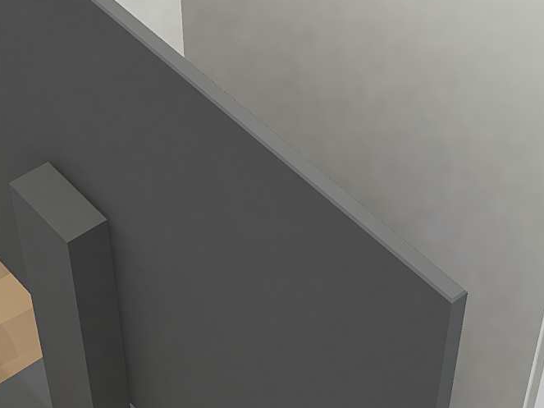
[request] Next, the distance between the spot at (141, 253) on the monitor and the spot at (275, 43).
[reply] Roughly 169 millimeters
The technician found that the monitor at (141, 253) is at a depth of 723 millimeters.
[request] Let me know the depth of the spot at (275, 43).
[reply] Roughly 825 millimeters
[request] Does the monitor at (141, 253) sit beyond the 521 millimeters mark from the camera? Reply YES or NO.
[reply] YES
